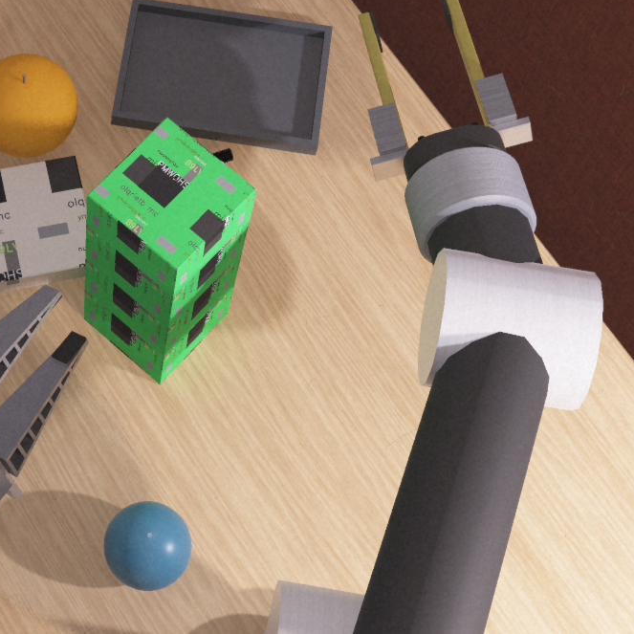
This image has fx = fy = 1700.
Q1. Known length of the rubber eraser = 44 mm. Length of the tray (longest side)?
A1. Around 151 mm long.

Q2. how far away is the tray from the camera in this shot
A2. Roughly 1266 mm.

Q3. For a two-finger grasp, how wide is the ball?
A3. About 56 mm across.

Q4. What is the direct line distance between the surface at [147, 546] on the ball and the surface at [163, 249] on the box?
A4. Close to 203 mm.

